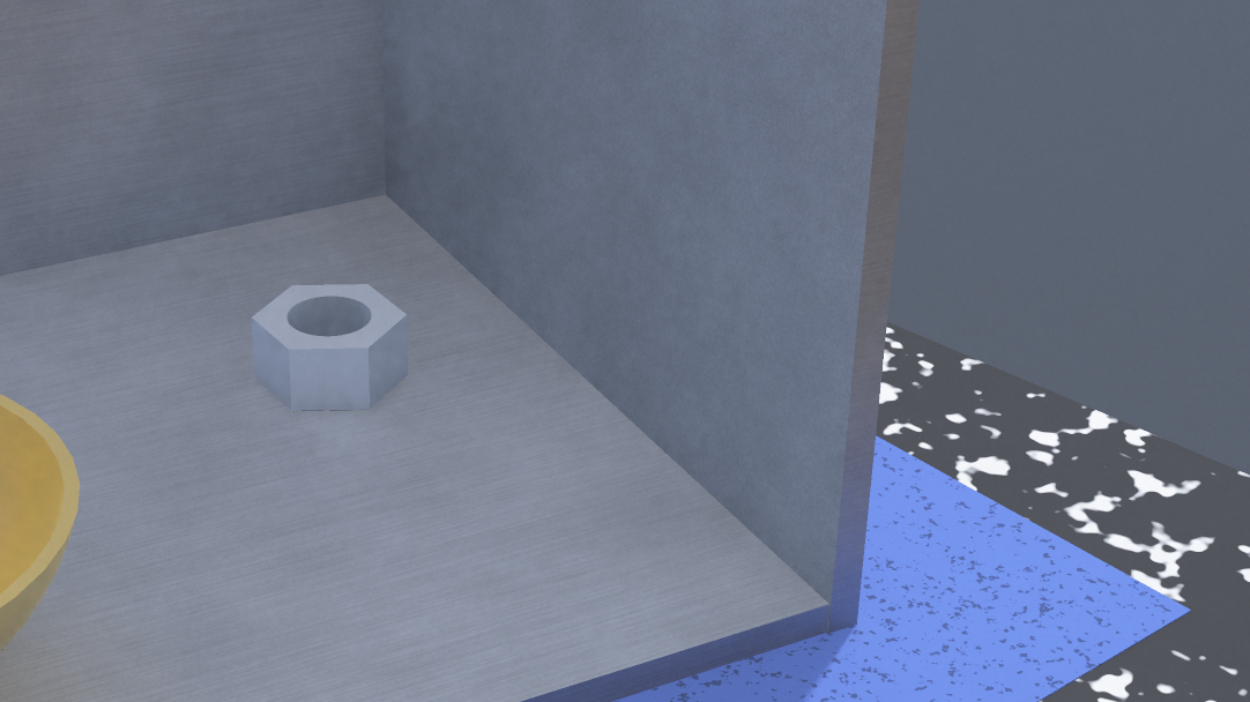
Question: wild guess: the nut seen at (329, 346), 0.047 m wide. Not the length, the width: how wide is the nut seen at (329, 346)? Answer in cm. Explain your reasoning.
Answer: Depth ≈ 57.5 cm
Edge pixels: (253, 349), (407, 345)
Apparent size = √((407 − 253)² + (349 − 345)²) = 154 px
Focal length ≈ 2400 px
True size = depth × apparent size ÷ focal length = 57.5 × 154 ÷ 2400 = 3.7 cm
